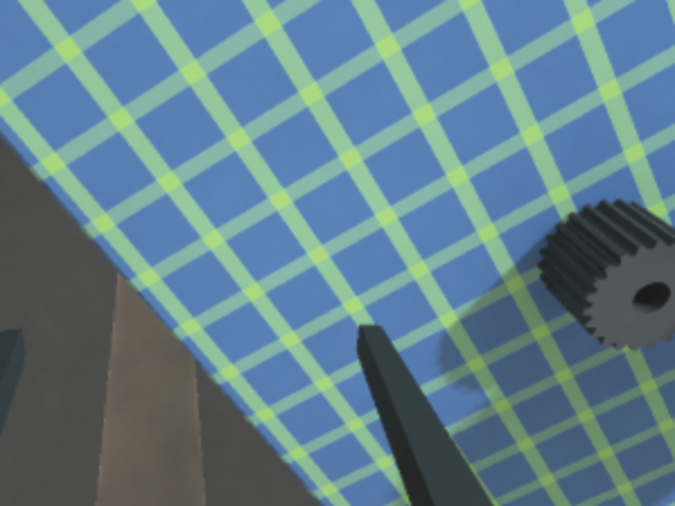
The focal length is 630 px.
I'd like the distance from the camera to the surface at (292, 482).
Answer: Around 1220 mm
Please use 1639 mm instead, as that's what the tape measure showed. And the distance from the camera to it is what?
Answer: 1639 mm
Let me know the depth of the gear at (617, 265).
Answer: Around 255 mm
